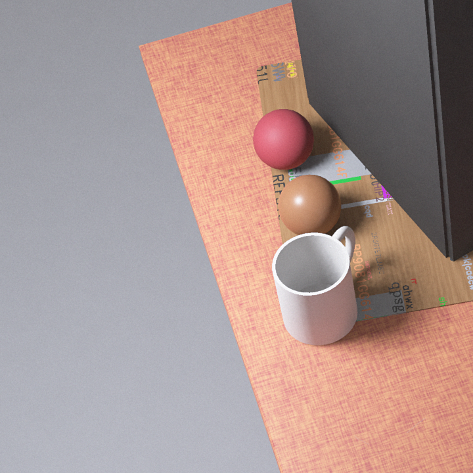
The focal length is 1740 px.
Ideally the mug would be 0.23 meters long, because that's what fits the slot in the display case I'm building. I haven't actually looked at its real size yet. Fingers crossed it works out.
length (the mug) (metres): 0.11
